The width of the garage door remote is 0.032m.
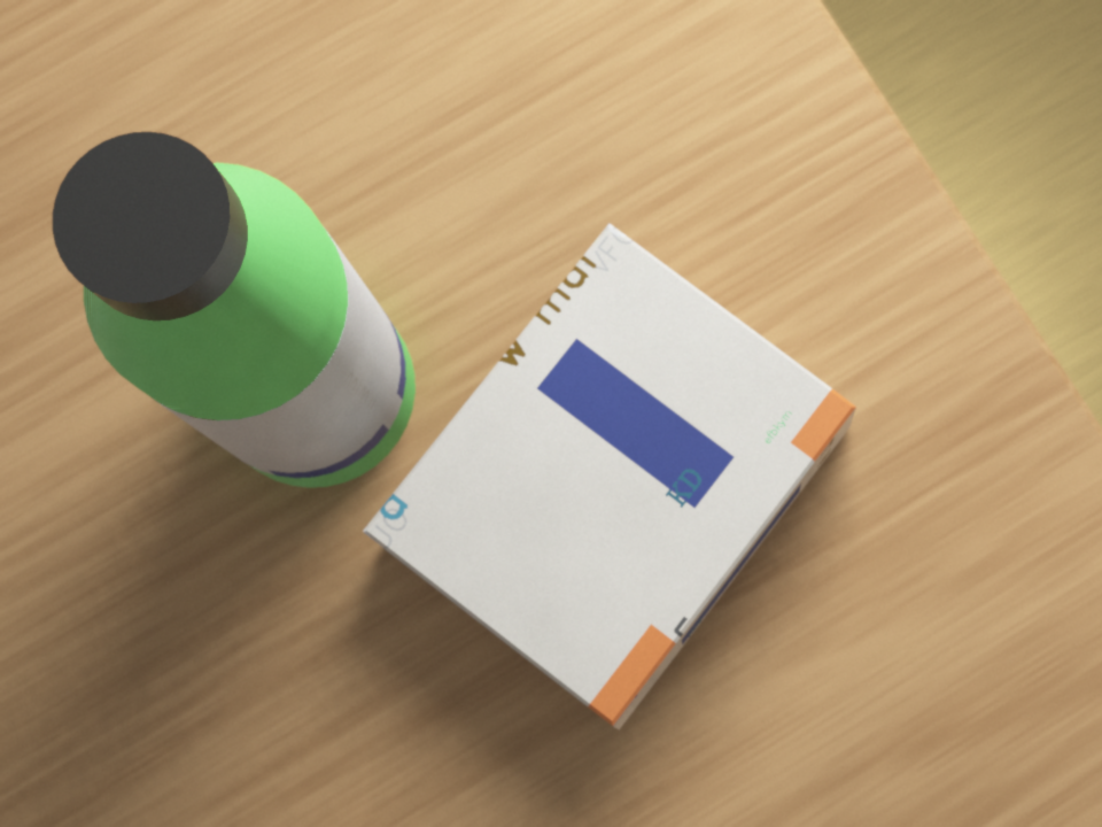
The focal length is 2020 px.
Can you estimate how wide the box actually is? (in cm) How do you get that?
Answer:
Depth: about 45.5 cm
Opposite edges: (486, 377), (740, 570)
Span in the image = sqrt((740 - 486)^2 + (570 - 377)^2) = 319 px
Actual span = depth * span in the image / focal length = 45.5 * 319 / 2020 = 7.2 cm
